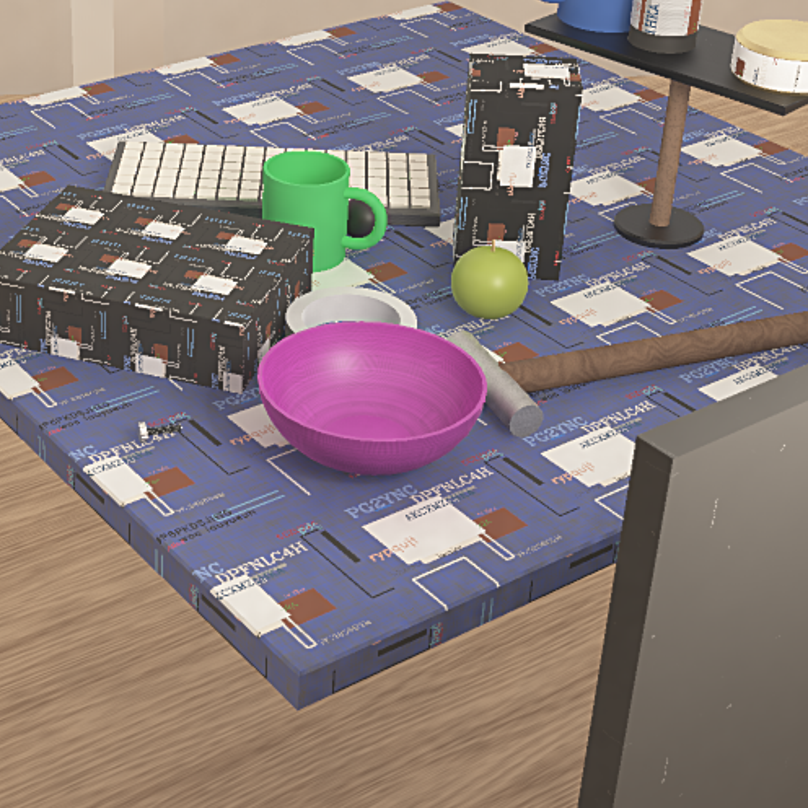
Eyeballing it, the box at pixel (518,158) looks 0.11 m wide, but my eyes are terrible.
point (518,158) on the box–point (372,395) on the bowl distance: 0.26 m
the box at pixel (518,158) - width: 0.09 m
